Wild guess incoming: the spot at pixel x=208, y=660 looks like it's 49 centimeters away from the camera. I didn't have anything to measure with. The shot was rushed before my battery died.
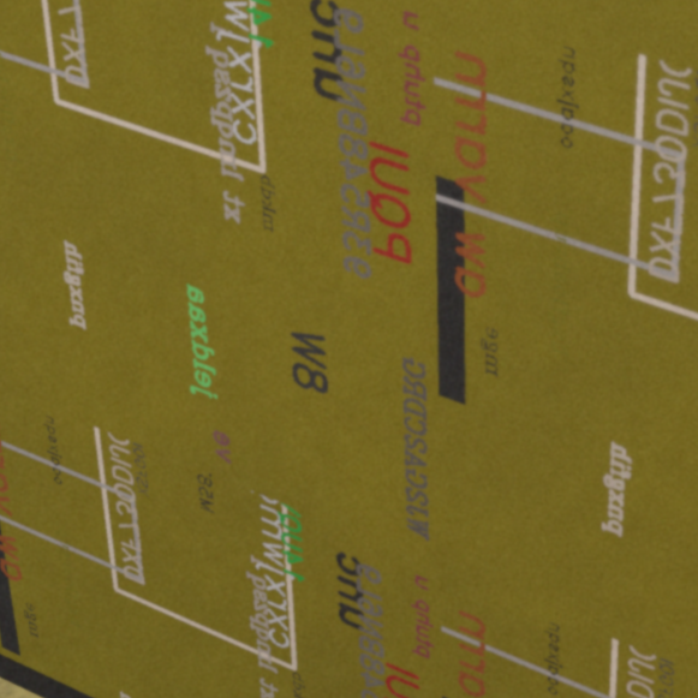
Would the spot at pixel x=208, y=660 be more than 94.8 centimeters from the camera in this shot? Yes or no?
No.

